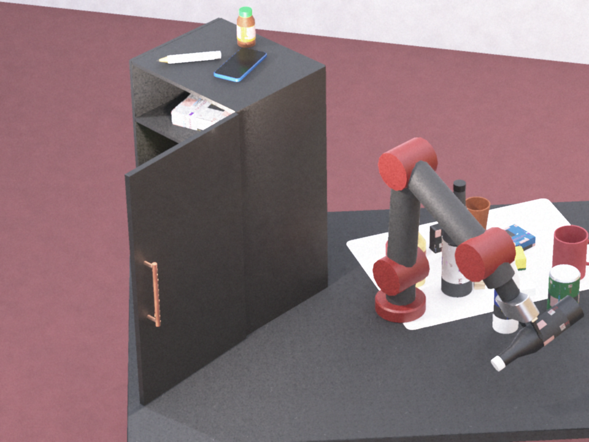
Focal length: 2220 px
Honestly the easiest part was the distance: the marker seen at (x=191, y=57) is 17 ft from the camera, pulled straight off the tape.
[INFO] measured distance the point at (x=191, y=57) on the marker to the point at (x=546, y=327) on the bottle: 3.4 ft
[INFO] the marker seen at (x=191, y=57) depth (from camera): 17 ft
